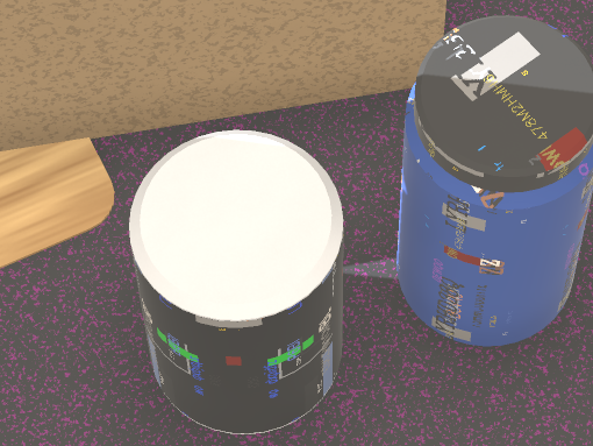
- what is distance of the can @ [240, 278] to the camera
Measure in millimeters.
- 752 mm
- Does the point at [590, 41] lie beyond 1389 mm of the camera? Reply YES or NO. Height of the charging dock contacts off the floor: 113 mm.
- NO
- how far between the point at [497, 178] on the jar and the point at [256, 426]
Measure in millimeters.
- 155 mm
